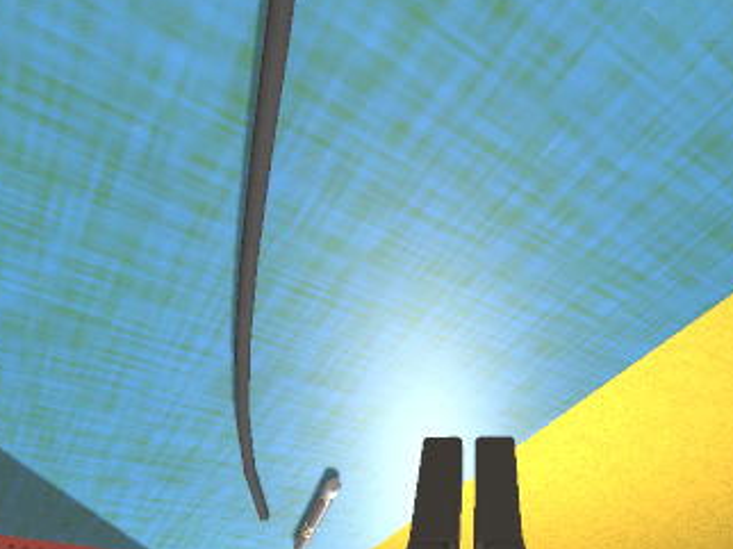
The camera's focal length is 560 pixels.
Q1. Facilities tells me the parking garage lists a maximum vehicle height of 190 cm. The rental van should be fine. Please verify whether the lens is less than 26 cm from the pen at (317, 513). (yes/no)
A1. No.

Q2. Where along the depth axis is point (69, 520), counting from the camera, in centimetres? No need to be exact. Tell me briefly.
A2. Point (69, 520) has a depth from the camera of 40 cm.

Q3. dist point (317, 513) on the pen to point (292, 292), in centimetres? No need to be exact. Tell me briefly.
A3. From point (317, 513) on the pen to point (292, 292) it is 20 cm.

